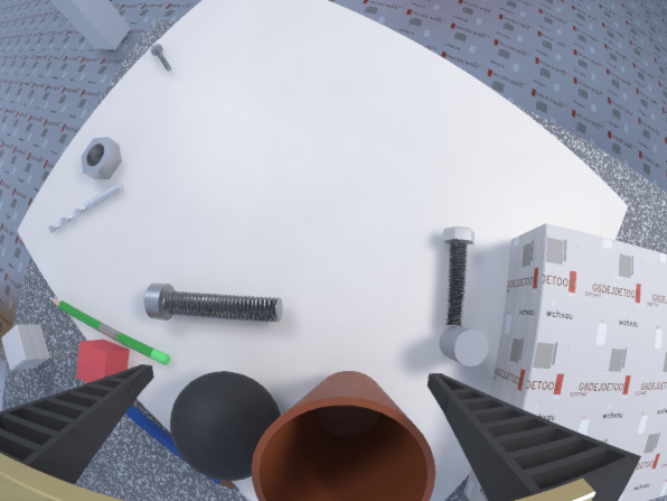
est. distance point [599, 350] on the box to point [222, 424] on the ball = 21.2 centimetres
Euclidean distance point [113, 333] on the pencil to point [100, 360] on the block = 2.8 centimetres
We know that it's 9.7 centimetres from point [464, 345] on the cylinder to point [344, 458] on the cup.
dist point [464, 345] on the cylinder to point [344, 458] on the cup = 9.7 centimetres
